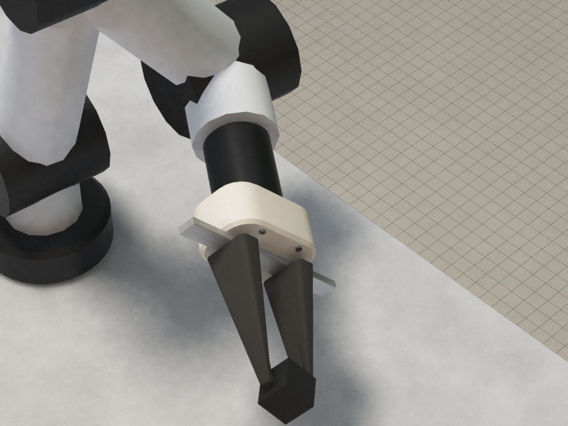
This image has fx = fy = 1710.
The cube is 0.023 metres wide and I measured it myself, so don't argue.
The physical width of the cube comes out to 0.023 metres.
